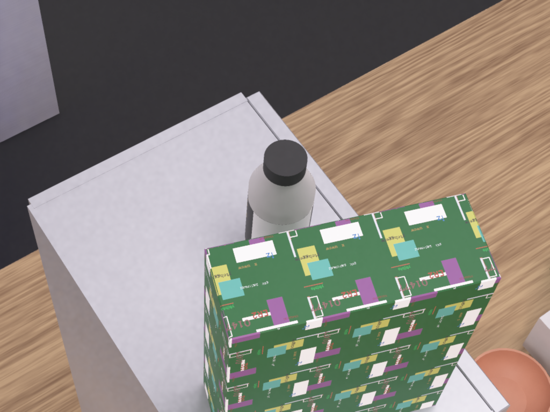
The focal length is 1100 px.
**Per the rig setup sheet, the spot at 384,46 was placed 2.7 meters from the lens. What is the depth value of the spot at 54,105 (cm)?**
Approximately 250.4 cm.

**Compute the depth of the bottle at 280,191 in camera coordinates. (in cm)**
Approximately 77.2 cm.

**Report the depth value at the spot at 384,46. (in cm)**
270 cm.

